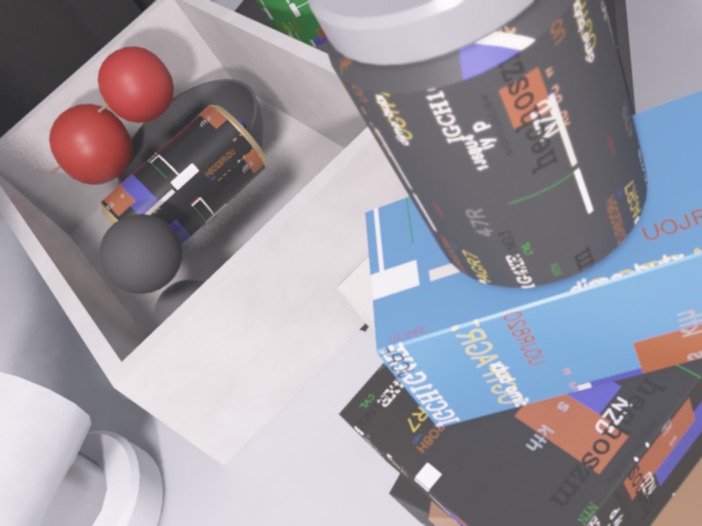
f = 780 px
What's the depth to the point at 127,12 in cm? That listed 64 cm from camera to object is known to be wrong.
82.6

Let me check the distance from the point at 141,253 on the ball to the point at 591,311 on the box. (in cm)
34.6

